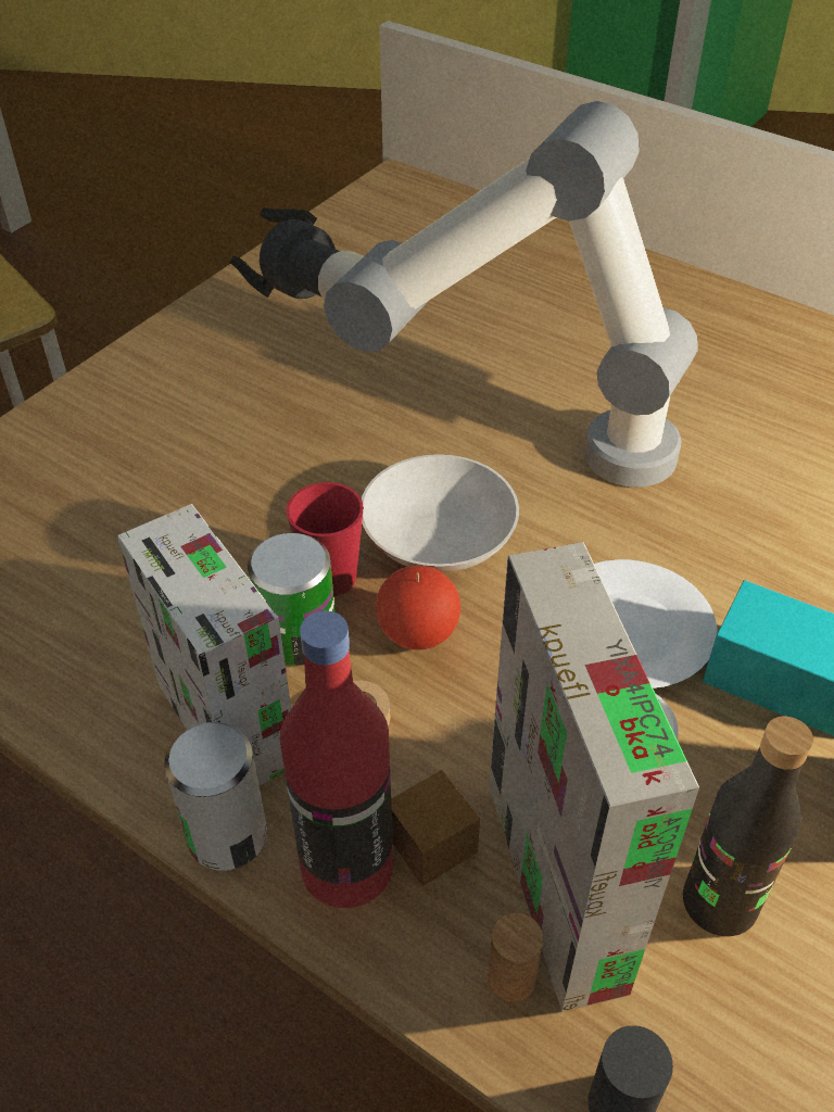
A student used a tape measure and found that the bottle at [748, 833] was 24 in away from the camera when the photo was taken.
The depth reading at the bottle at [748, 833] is 24 in.
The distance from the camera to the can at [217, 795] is 25.7 in.
